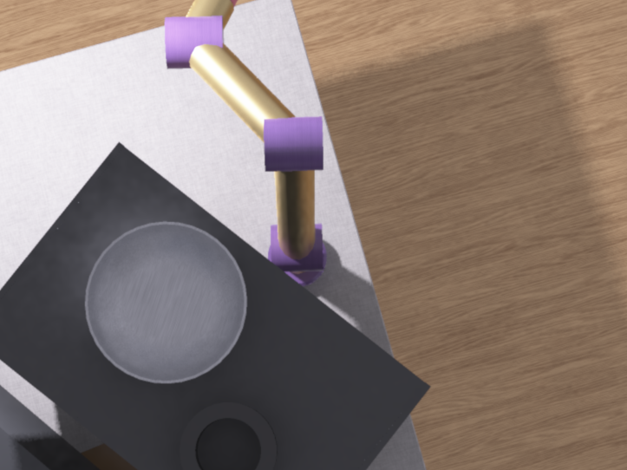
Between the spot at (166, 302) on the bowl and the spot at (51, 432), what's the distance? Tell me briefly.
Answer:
roughly 2.3 ft
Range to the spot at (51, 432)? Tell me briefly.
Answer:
Looks like 9.9 ft.
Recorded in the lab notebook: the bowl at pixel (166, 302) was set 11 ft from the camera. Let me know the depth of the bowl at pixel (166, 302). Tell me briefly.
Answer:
I'll go with the given 11 ft.
